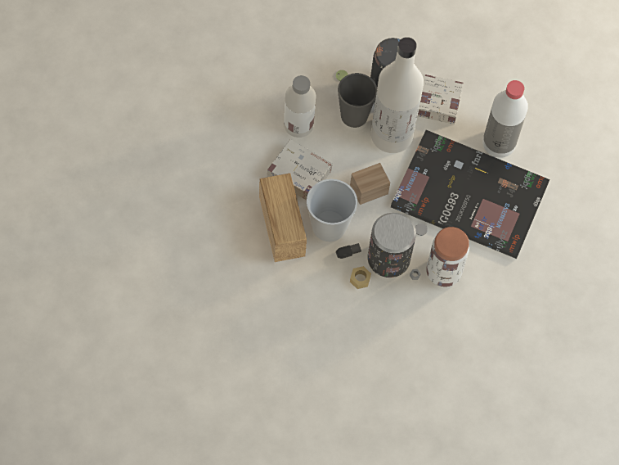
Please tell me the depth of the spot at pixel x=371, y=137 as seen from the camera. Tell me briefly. 2.89 metres.
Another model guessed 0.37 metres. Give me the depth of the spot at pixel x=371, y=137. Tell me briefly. About 2.89 metres.
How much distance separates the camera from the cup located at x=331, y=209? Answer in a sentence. The depth is 2.82 metres.
